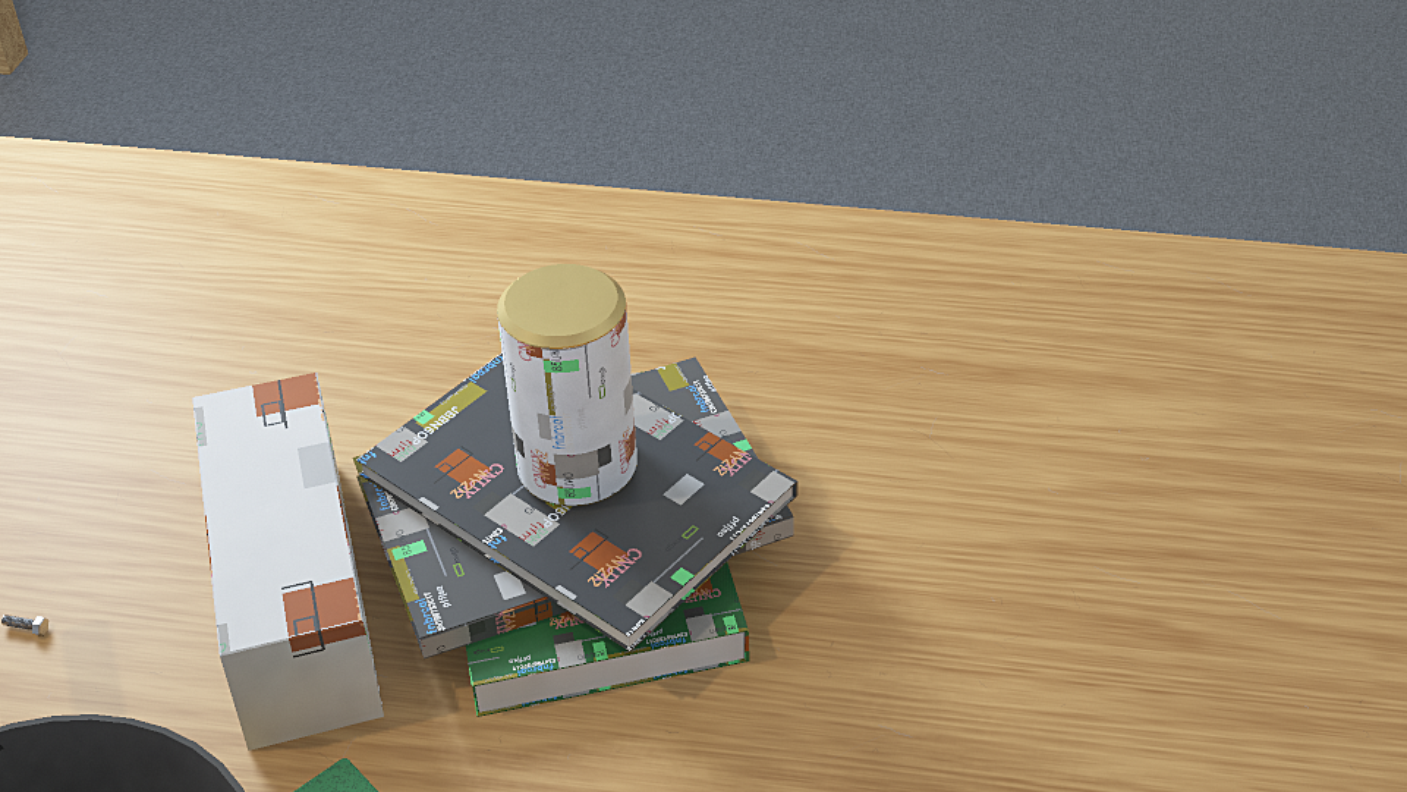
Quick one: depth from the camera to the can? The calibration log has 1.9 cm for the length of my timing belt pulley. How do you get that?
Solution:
True size ≈ 13.2 cm
Edge pixels: (556, 264), (586, 503)
Size in pixels = √((586 - 556)² + (503 - 264)²) = 241 px
Focal length ≈ 1820 px
Depth = focal length · true size / size in pixels = 1820 · 13.2 / 241 = 99.7 cm
